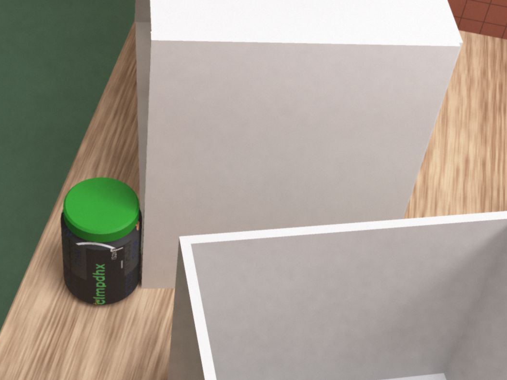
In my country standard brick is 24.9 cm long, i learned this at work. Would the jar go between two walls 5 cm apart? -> no
